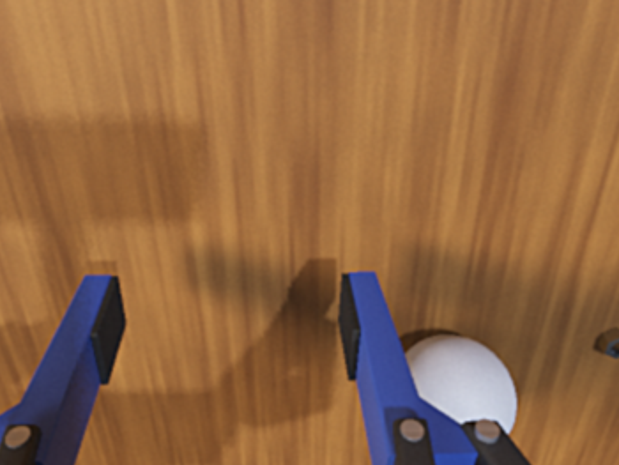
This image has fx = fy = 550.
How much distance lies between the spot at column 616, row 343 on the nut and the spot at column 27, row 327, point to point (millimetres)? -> ~217 mm
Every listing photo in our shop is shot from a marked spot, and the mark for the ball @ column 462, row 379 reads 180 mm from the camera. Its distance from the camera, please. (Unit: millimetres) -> 180 mm
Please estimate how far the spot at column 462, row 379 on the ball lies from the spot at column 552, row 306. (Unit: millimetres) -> ~49 mm
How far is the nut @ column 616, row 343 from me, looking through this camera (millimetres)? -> ~216 mm
